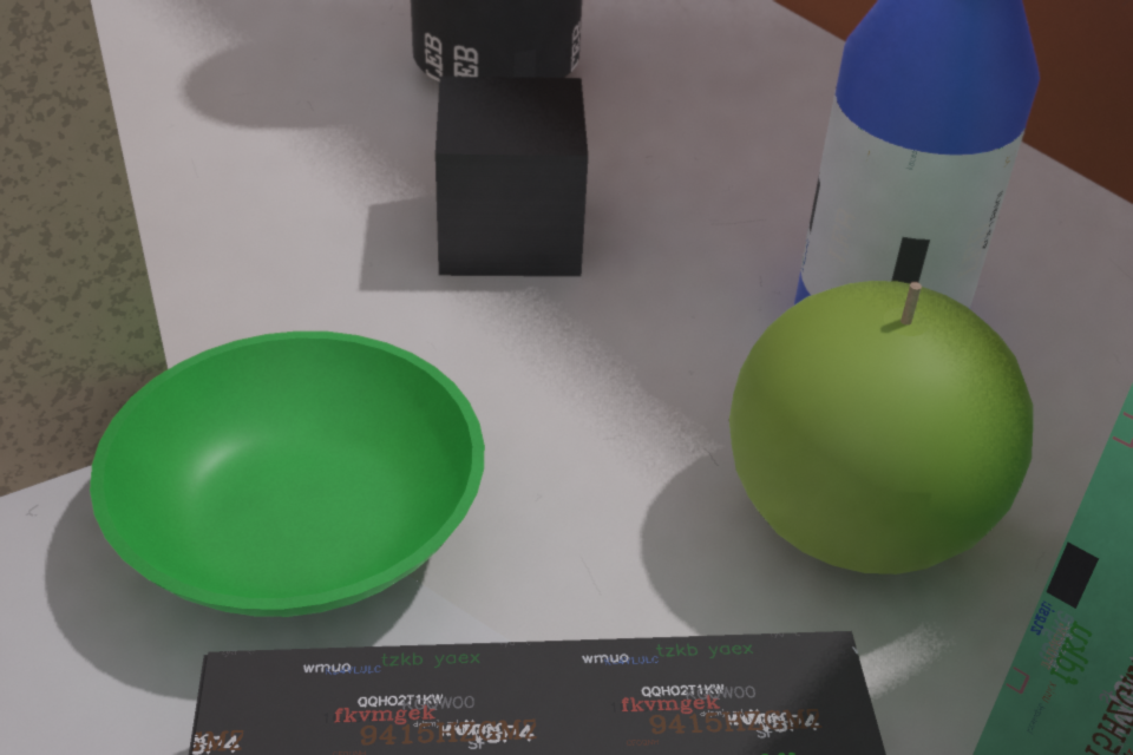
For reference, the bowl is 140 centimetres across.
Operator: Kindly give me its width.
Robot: About 9 centimetres, going by the photo. Is 140 centimetres a typo?
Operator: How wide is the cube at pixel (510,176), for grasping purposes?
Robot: My estimate is 4.4 centimetres.
